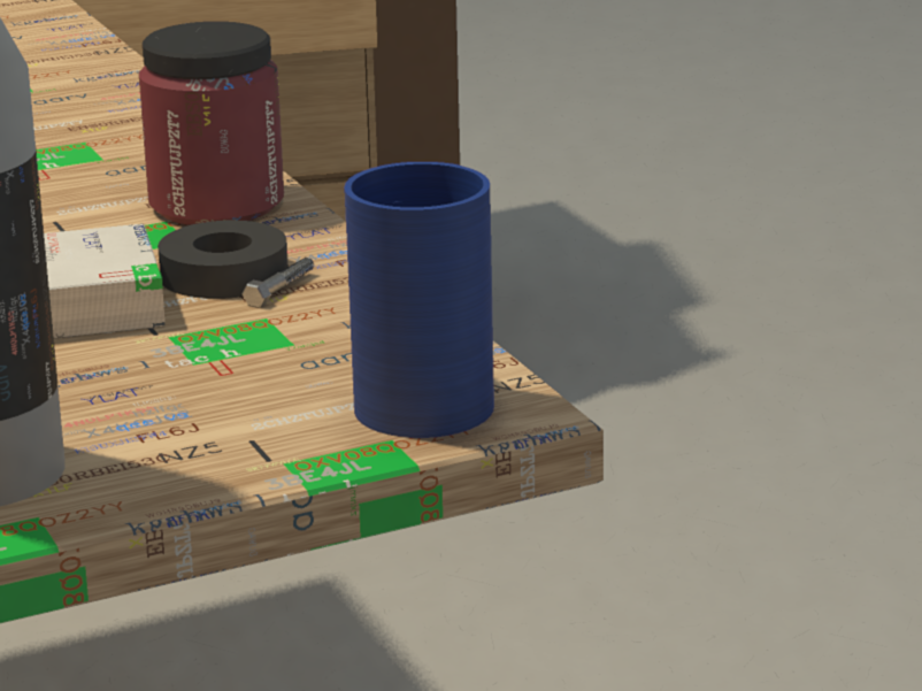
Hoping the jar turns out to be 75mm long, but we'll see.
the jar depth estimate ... 1321mm
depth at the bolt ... 1239mm
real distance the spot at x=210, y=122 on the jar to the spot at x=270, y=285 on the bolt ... 130mm
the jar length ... 116mm
